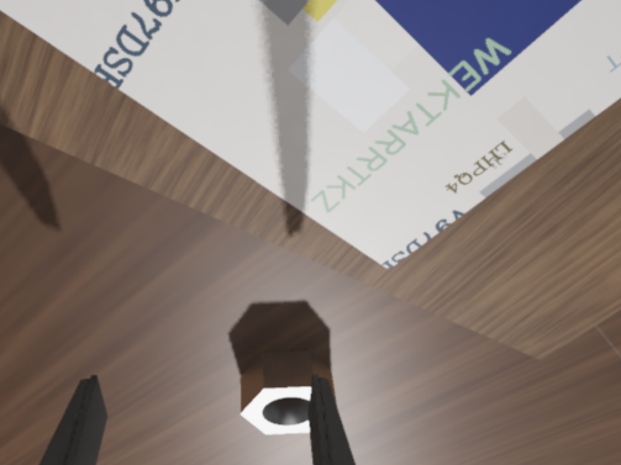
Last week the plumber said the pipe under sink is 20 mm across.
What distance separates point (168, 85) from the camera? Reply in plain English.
Approximately 104 mm.
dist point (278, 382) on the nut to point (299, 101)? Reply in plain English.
approx 84 mm
